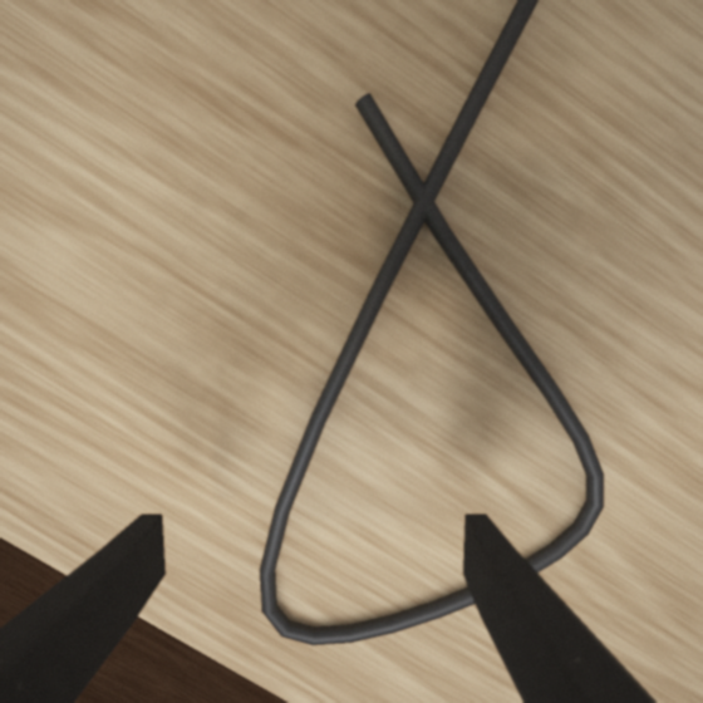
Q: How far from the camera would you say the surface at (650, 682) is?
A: approx. 184 mm
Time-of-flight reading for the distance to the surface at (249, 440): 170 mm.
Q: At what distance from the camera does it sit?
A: 170 mm
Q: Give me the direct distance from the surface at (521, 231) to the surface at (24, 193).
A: approx. 175 mm
